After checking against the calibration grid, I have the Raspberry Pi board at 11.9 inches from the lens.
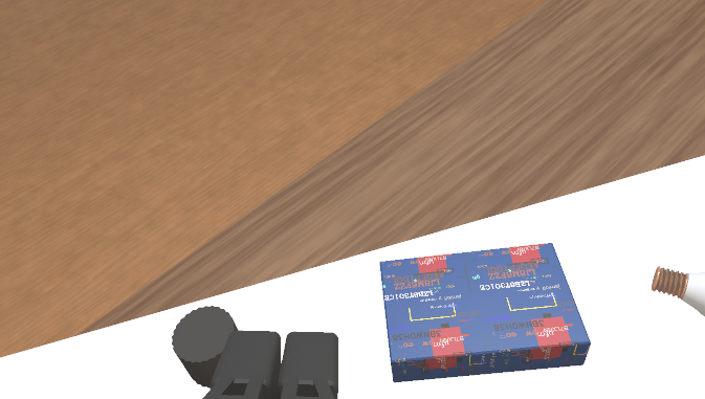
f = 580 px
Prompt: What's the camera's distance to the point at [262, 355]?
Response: 4 inches

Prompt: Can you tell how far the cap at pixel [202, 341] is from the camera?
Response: 11.7 inches

